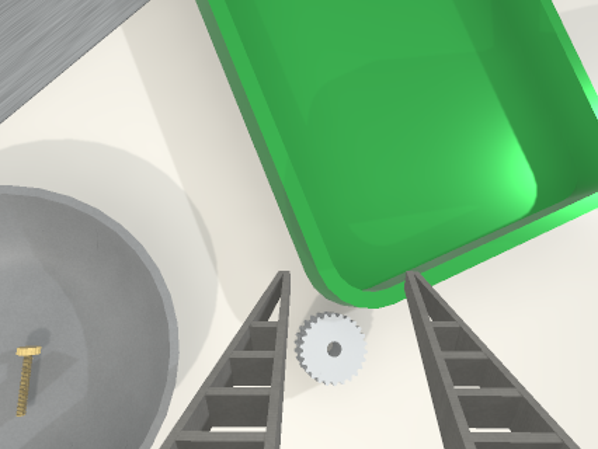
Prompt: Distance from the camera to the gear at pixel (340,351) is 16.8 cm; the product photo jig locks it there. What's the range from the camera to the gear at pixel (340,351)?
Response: 16.8 cm.

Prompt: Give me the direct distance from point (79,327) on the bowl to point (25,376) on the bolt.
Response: 2.2 cm.

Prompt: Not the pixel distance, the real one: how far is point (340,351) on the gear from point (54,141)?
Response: 14.3 cm.

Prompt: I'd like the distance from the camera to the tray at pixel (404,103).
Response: 20.1 cm.

